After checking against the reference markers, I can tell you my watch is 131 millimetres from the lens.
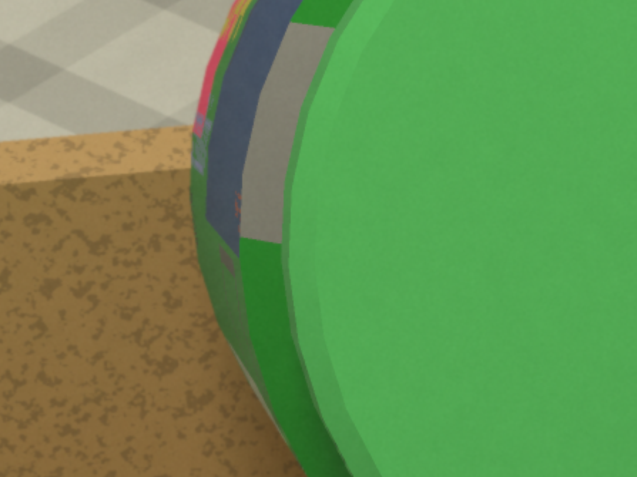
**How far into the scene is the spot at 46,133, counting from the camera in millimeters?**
724 millimetres

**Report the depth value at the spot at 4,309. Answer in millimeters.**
584 millimetres

